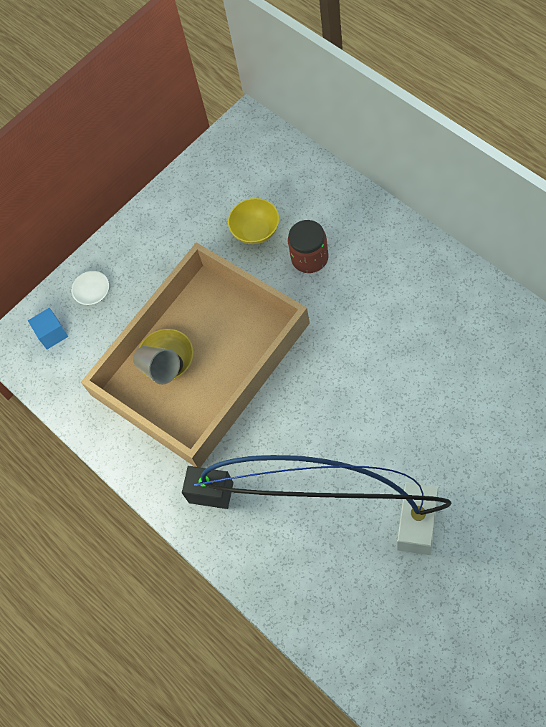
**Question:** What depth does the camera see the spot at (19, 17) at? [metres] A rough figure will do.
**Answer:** 3.5 metres

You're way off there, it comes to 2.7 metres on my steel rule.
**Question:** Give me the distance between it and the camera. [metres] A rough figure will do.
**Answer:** 2.7 metres

